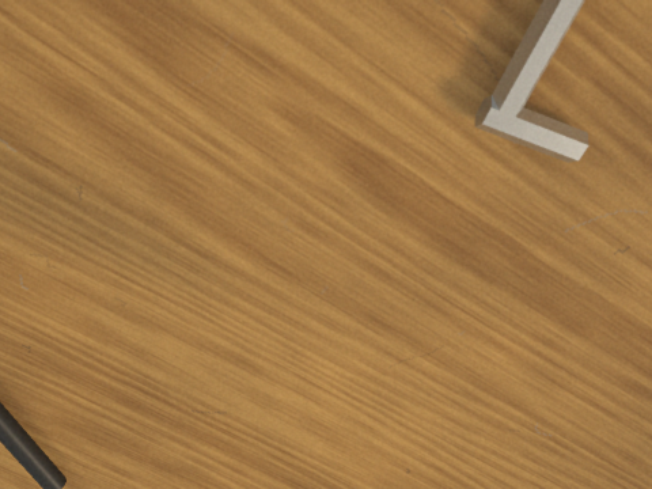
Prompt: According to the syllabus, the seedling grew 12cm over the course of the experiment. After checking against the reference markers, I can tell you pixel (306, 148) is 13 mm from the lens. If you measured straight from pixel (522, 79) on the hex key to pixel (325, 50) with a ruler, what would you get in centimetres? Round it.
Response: 4cm

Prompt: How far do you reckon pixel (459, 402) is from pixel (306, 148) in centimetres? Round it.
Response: 9cm

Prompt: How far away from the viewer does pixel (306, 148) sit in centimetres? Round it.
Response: I think there's been a mix-up: it looks like 13cm, not 13 mm.

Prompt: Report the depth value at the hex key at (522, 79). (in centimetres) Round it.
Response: 11cm

